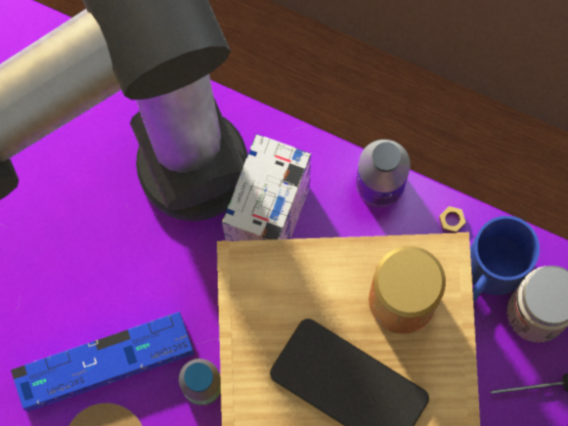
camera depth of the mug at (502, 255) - 2.04 m.
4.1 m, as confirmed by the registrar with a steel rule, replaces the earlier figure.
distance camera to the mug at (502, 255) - 4.1 m.
